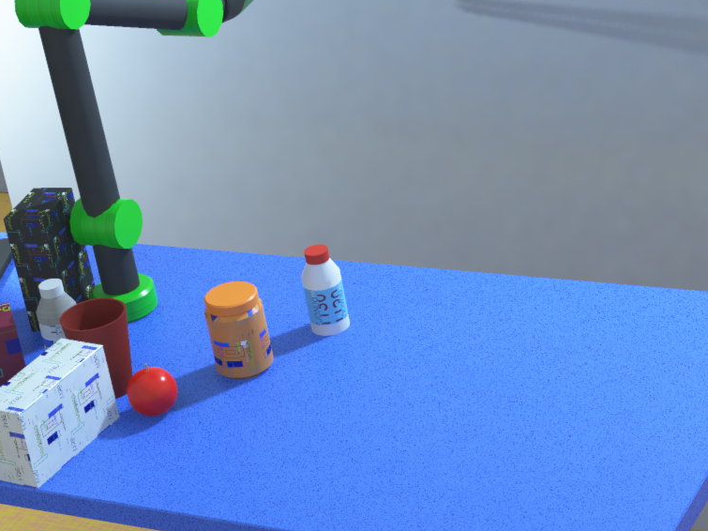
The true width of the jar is 0.07 m.
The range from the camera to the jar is 2.66 m.
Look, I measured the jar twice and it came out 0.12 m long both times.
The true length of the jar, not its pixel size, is 0.12 m.
